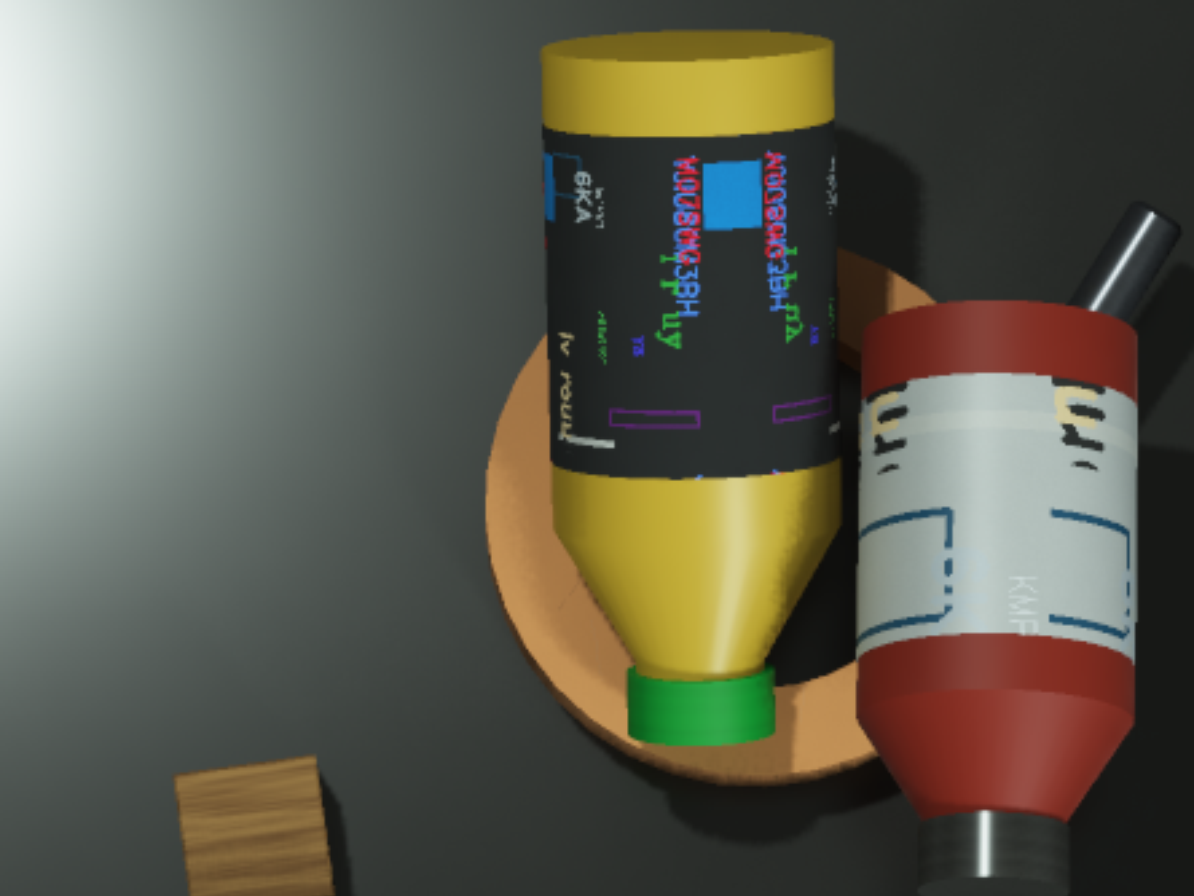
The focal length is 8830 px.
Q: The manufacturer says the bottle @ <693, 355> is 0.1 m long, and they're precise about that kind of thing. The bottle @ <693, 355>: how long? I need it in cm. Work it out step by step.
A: Actual size = 10.0 cm (as stated)
So the length is 10.0 cm.
